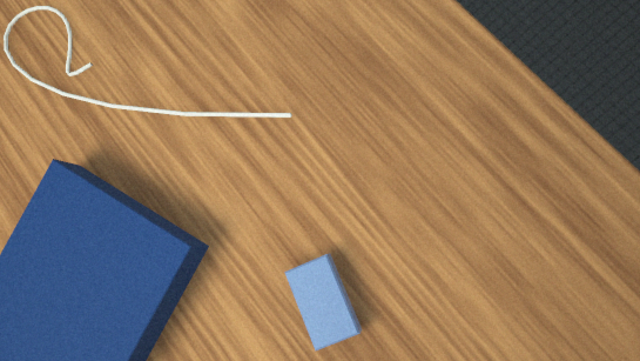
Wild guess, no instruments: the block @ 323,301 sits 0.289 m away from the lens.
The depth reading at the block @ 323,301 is 0.33 m.
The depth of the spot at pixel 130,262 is 0.343 m.
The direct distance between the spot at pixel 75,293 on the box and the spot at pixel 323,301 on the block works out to 0.19 m.
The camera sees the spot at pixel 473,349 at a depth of 0.326 m.
